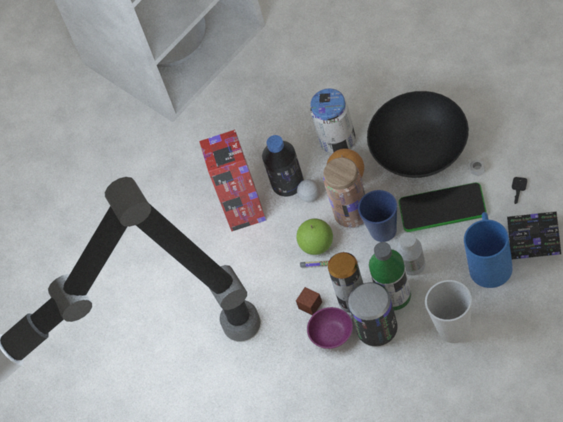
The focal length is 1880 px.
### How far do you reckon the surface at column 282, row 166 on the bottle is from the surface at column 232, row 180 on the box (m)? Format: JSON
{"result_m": 0.12}

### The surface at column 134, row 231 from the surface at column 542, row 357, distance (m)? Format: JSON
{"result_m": 0.81}

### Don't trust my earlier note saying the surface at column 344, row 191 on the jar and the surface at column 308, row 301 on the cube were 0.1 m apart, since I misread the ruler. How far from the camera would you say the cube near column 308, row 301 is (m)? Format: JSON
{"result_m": 3.37}

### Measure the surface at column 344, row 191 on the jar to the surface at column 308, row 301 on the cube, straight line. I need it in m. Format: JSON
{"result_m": 0.21}

